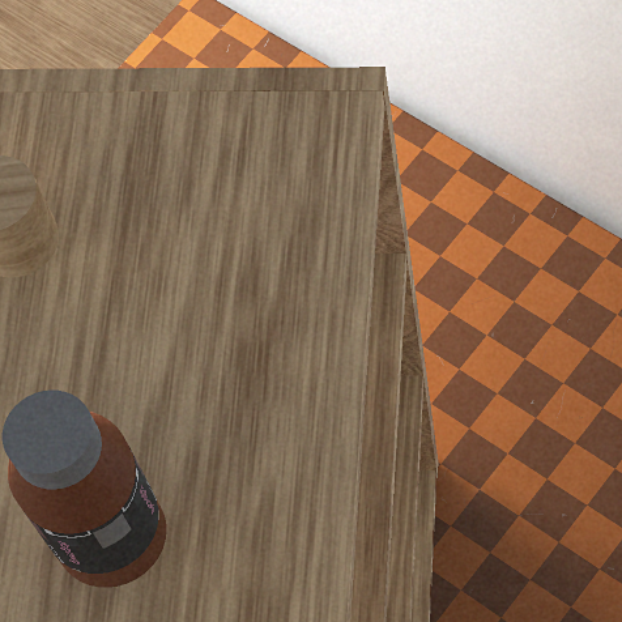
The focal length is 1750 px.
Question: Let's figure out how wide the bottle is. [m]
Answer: About 0.041 meters.

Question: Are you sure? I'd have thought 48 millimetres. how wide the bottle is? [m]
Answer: About 0.041 meters.

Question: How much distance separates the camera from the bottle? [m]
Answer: About 0.58 meters.

